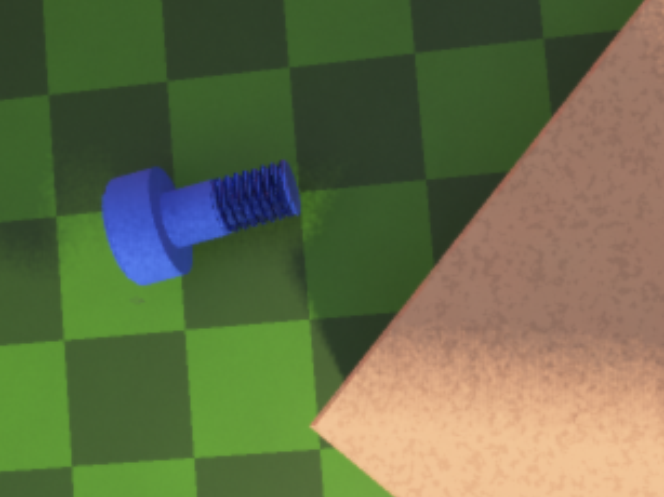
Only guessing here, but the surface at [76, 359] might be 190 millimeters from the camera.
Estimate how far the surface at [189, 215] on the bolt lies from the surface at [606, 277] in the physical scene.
roughly 84 millimeters
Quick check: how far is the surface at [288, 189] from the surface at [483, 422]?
roughly 64 millimeters
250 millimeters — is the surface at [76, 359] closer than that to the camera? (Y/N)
Y
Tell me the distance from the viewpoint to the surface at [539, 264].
roughly 151 millimeters
